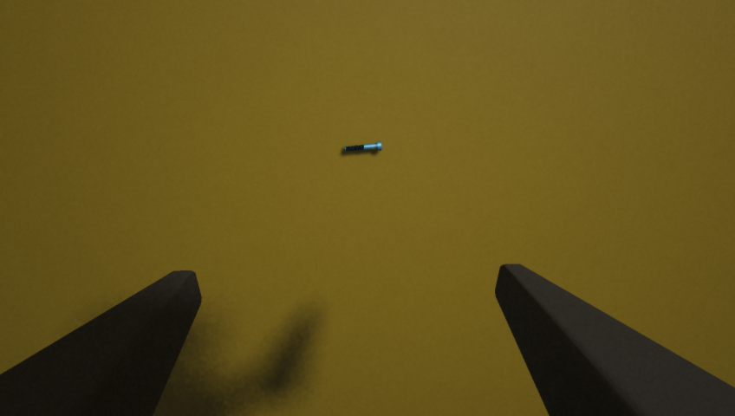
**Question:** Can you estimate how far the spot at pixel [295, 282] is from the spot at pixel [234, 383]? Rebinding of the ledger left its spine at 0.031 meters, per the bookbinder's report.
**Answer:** Roughly 0.101 meters.

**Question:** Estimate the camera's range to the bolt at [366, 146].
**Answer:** Roughly 0.17 meters.

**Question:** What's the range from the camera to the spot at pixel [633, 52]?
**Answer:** Roughly 0.159 meters.

